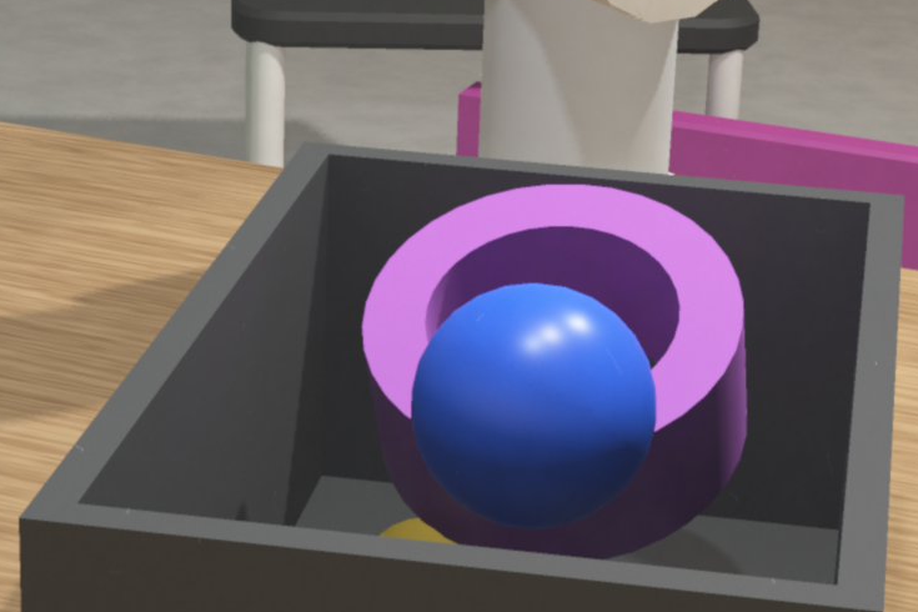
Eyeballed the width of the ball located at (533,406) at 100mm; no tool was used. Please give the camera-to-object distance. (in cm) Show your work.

True size ≈ 6.5 cm
Edge pixels: (411, 406), (655, 406)
Size in pixels = 655 − 411 = 244 px
Focal length ≈ 2700 px
Depth = focal length × true size / size in pixels = 2700 × 6.5 / 244 = 71.9 cm
